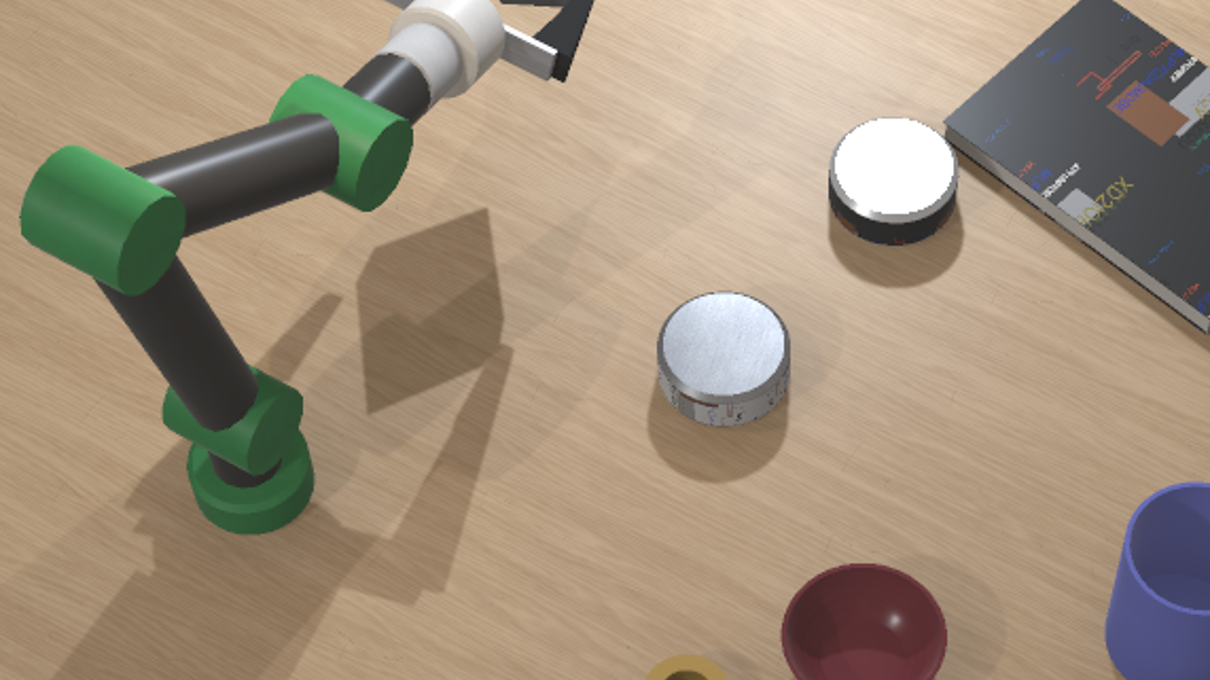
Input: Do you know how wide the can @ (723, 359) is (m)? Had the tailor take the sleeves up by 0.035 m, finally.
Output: 0.08 m
